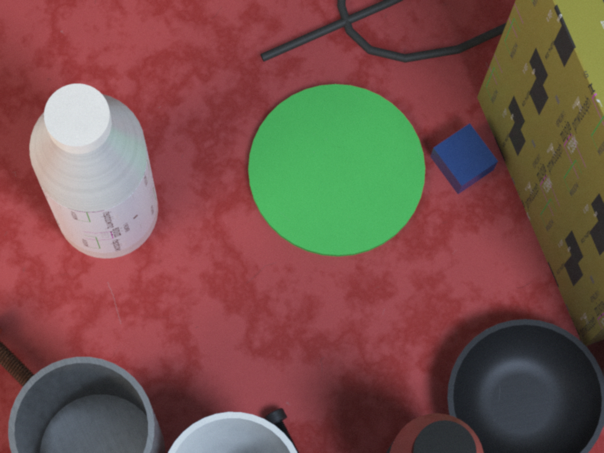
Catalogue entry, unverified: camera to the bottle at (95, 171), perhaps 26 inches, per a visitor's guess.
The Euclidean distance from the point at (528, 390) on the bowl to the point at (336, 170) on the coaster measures 6 inches.
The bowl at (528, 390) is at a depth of 39 inches.
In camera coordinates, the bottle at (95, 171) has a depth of 34 inches.
